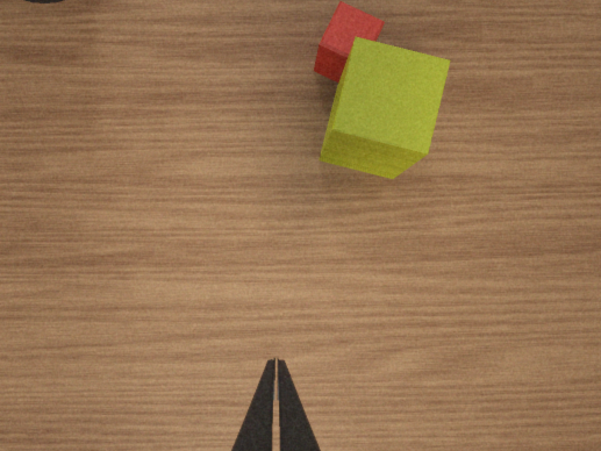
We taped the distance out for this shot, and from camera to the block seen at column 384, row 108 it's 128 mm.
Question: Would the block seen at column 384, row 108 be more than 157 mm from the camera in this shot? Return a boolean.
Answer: false

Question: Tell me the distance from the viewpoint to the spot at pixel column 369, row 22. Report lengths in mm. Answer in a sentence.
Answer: The camera is 149 mm from the spot at pixel column 369, row 22.

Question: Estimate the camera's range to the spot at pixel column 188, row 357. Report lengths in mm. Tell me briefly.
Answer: 145 mm.

